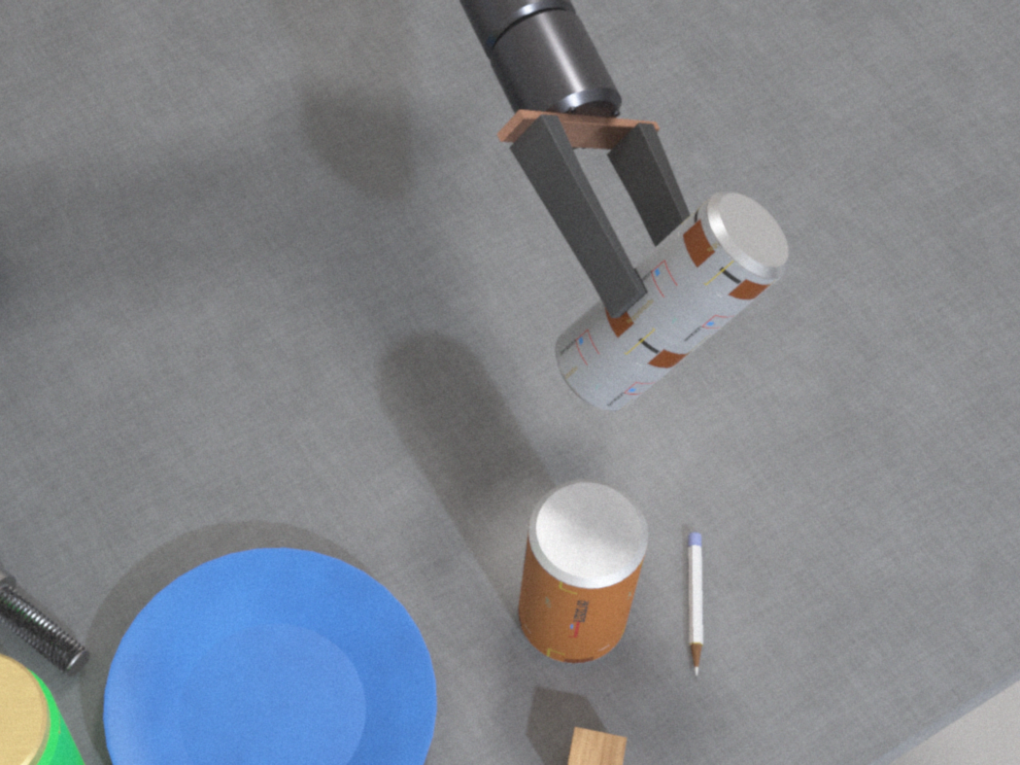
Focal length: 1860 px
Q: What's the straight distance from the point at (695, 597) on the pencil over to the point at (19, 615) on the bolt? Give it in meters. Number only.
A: 0.405
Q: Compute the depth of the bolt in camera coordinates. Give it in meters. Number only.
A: 1.104
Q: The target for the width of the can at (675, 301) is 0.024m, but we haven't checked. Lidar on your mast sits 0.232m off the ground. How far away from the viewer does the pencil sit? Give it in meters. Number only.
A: 1.13
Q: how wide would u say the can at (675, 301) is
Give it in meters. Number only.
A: 0.052
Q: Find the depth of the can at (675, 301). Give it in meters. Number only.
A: 0.934
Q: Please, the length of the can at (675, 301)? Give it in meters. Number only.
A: 0.139
